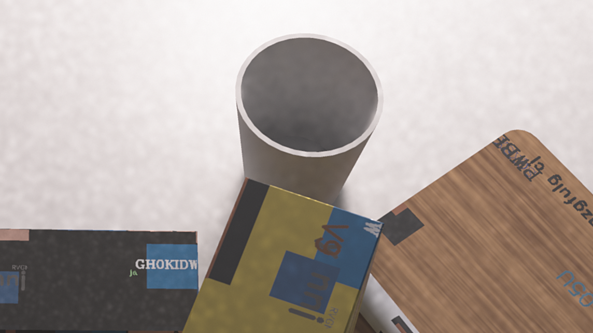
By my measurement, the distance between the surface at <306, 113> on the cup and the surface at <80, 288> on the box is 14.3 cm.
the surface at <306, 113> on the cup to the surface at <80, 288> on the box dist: 14.3 cm
